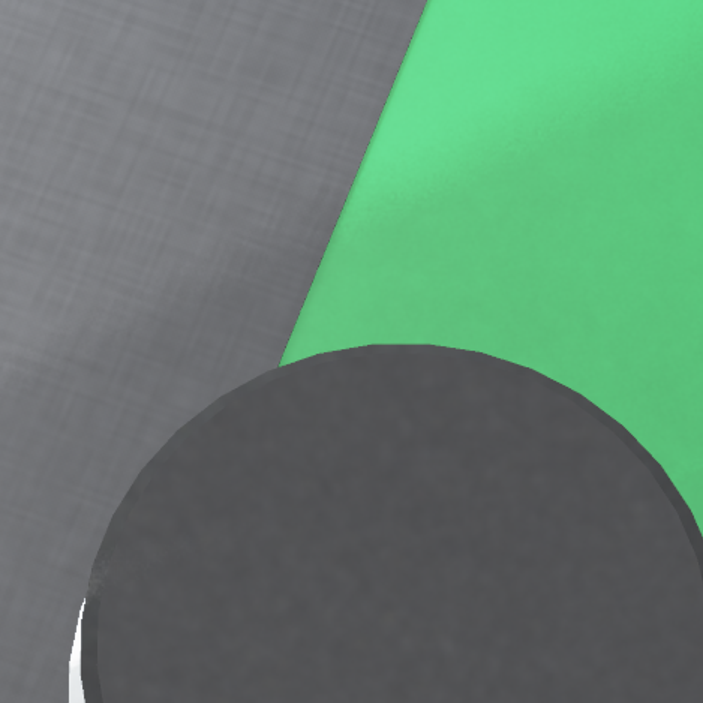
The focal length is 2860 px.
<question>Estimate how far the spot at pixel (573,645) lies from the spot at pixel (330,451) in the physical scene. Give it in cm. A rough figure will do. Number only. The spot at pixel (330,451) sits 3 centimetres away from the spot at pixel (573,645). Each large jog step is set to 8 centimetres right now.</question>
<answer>3</answer>
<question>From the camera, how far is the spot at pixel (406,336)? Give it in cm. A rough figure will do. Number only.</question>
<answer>39</answer>
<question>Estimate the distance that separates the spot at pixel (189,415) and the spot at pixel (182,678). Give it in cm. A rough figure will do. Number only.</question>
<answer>12</answer>
